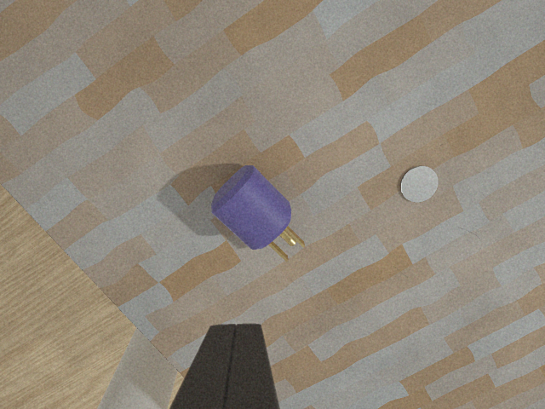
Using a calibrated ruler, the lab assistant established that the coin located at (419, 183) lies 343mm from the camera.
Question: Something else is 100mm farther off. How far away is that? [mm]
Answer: 443mm

